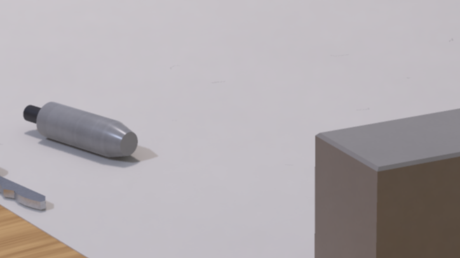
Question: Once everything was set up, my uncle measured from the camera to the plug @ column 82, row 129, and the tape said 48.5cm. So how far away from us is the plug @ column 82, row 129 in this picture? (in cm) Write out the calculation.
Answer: Distance = 48.5 cm, as given
Answer: 48.5 cm
